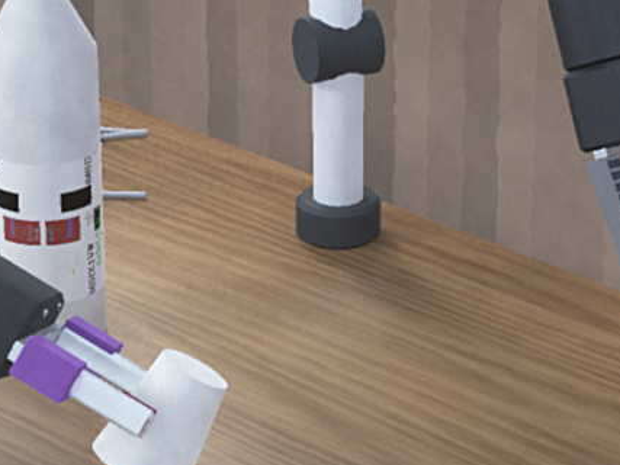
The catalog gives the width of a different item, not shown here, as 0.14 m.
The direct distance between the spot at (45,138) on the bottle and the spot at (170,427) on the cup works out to 0.41 m.
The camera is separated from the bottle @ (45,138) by 2.24 m.
